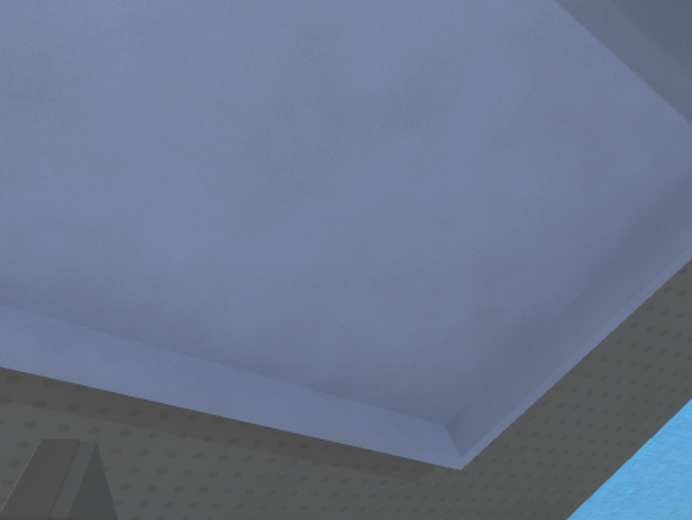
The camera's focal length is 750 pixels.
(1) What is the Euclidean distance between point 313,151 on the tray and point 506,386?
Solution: 12.1 centimeters
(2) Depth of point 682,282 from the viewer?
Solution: 26.2 centimeters
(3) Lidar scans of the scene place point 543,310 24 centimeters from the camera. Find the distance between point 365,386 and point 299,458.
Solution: 4.1 centimeters
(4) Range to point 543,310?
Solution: 24 centimeters
